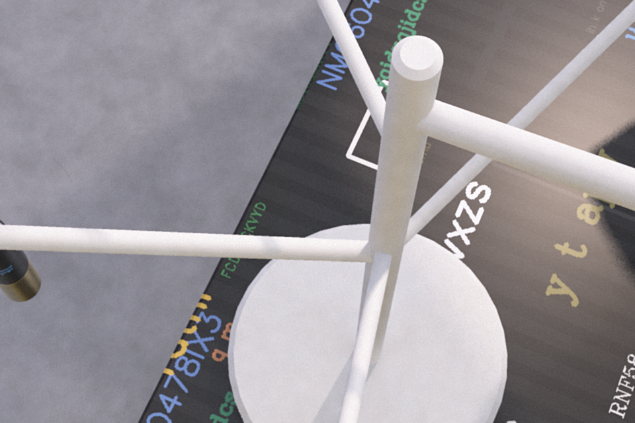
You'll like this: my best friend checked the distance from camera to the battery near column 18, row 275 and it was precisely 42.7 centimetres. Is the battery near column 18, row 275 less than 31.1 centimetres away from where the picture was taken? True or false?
false
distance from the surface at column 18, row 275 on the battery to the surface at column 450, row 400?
about 24.4 centimetres
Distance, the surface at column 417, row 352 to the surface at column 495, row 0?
about 23.1 centimetres
